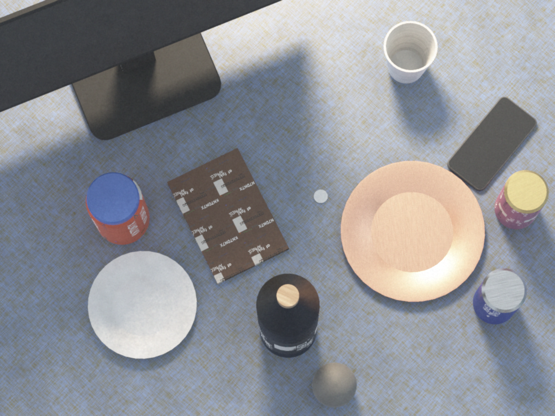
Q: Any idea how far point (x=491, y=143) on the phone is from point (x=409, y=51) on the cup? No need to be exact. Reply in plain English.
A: I get 20 centimeters.
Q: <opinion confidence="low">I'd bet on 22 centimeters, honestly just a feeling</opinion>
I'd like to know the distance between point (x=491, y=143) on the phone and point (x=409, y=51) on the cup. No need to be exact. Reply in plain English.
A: 20 centimeters
